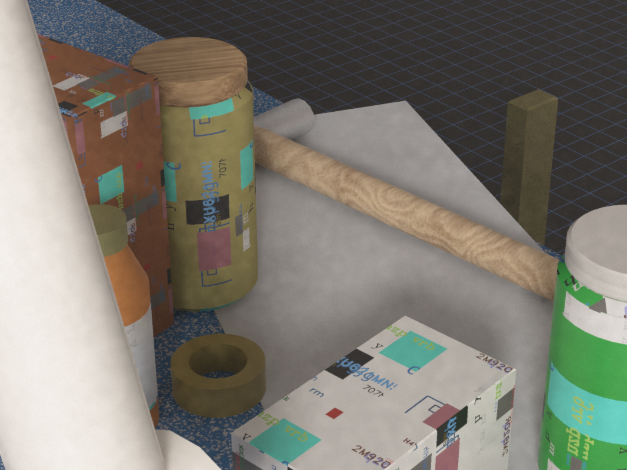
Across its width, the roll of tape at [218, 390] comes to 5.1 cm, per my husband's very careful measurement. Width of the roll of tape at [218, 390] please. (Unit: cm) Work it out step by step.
Physical size = 5.1 cm (as stated)
So the width is 5.1 cm.
